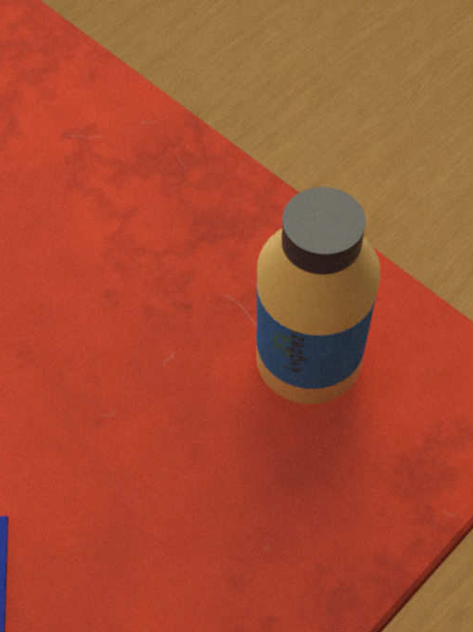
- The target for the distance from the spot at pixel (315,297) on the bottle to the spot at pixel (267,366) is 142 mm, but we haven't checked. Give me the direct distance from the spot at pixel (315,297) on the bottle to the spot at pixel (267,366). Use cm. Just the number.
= 6.5
